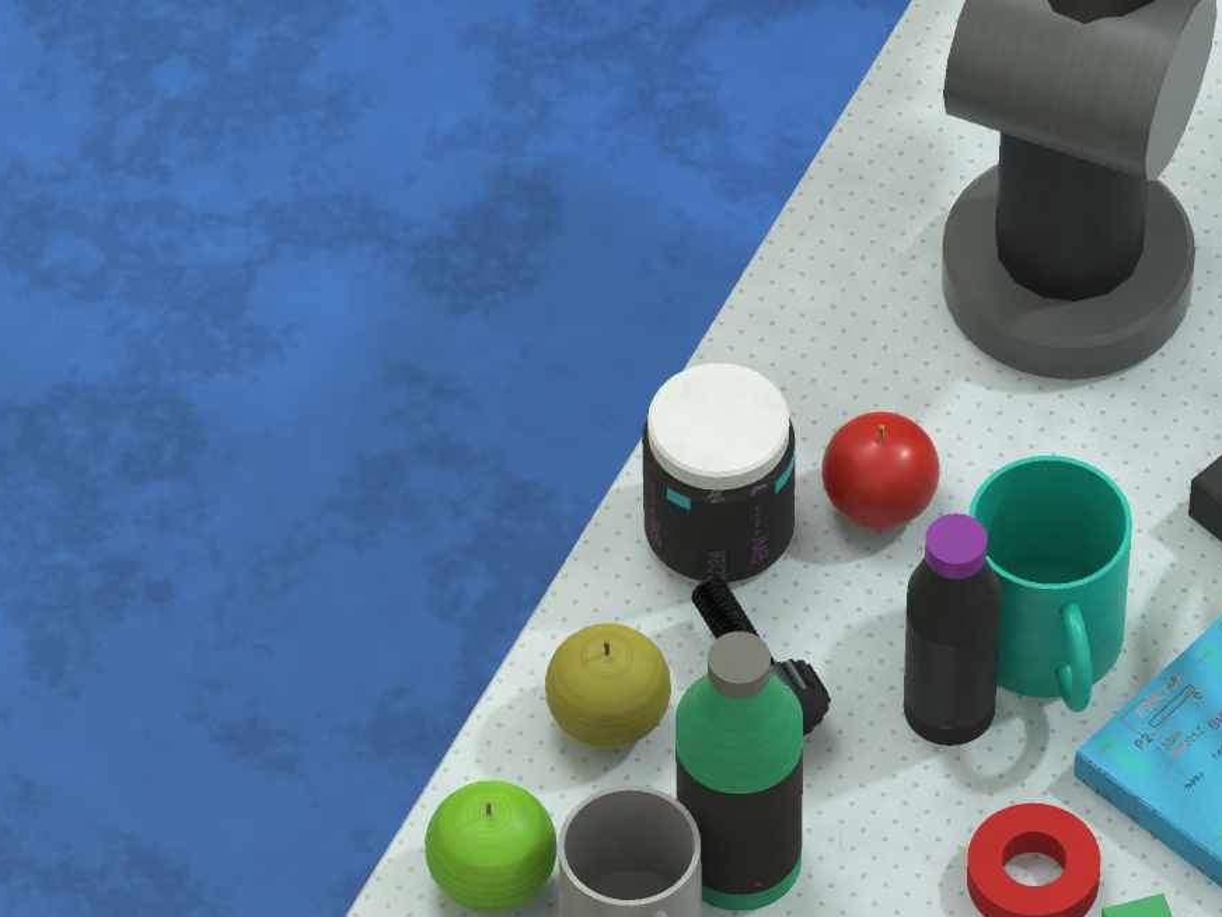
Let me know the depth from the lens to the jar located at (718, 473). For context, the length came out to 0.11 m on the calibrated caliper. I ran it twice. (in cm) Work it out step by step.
Real size ≈ 11.0 cm (your figure)
Edges: (718, 363), (718, 576)
Apparent size = 576 - 363 = 213 px
Focal length ≈ 7130 px
Depth = focal length · real size / apparent size = 7130 · 11.0 / 213 = 368.2 cm
